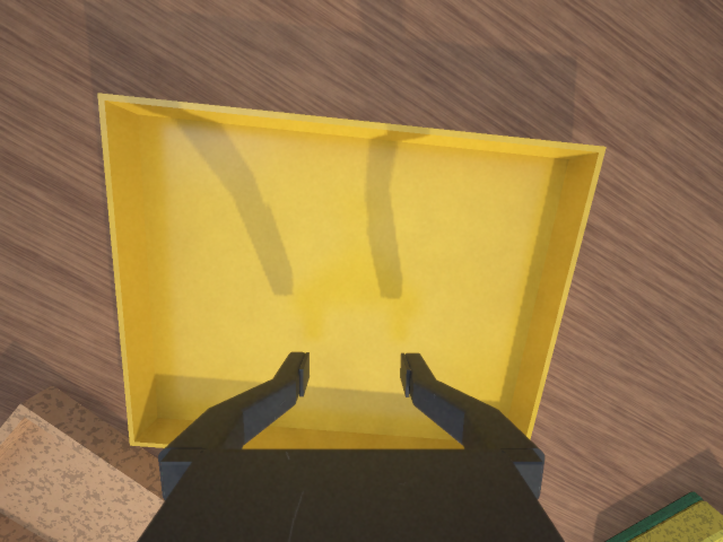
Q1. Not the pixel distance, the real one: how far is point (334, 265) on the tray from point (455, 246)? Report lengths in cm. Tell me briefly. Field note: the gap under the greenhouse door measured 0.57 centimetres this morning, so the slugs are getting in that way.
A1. ~7.5 centimetres

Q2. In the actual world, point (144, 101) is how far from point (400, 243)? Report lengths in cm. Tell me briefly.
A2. roughly 14.8 centimetres

